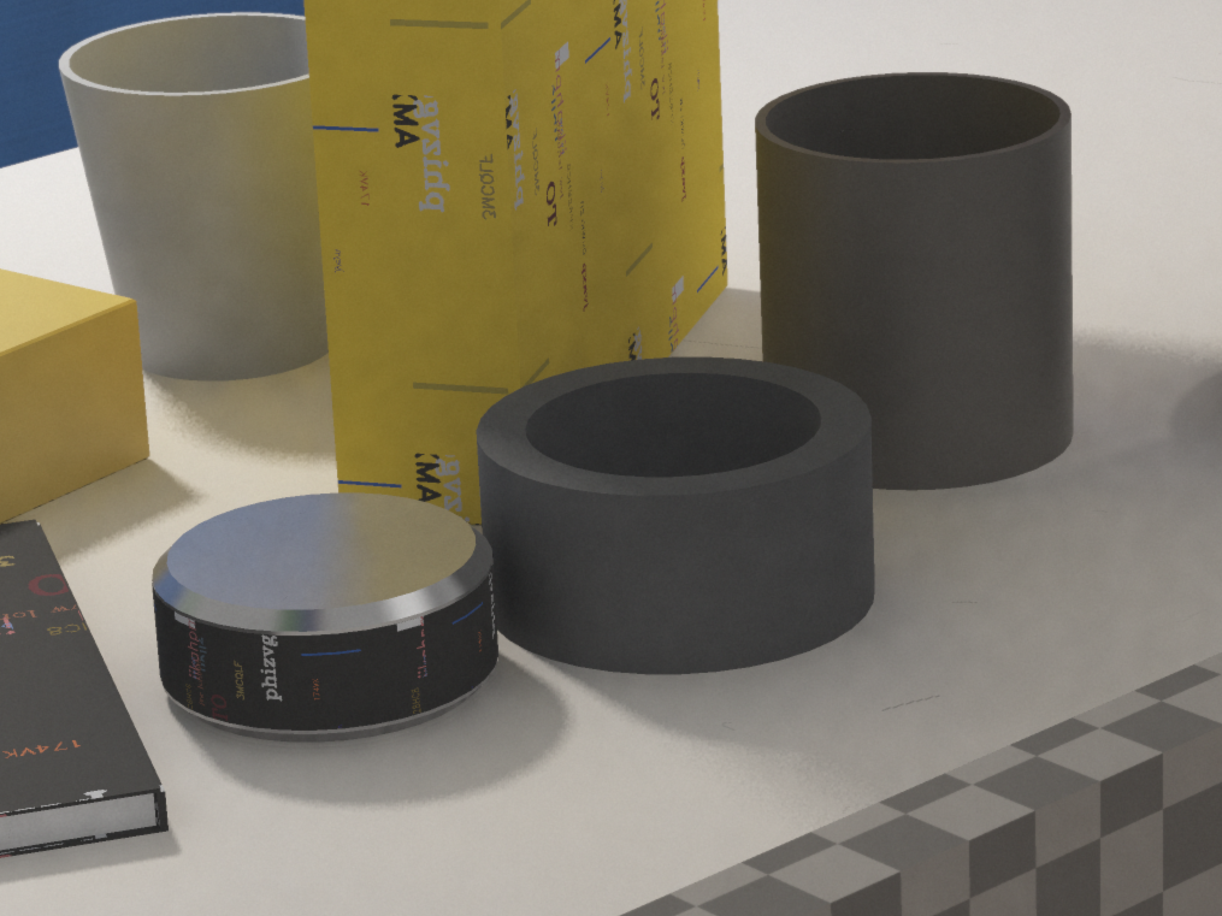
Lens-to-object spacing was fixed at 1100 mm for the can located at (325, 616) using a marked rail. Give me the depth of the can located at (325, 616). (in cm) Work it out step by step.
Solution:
Distance ≈ 110.0 cm (your figure)
There's nothing to calculate: the depth is 110.0 cm.
